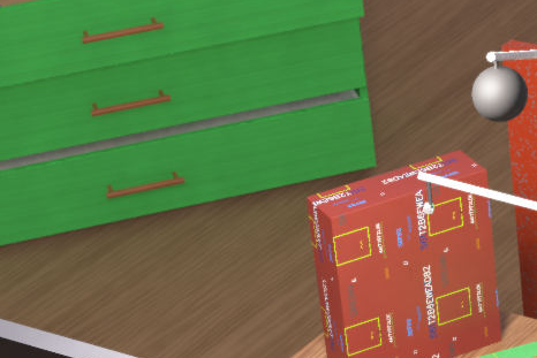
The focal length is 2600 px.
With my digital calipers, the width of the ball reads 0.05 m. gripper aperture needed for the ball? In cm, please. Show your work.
Actual size = 5.0 cm (from the question)
So the width is 5.0 cm.
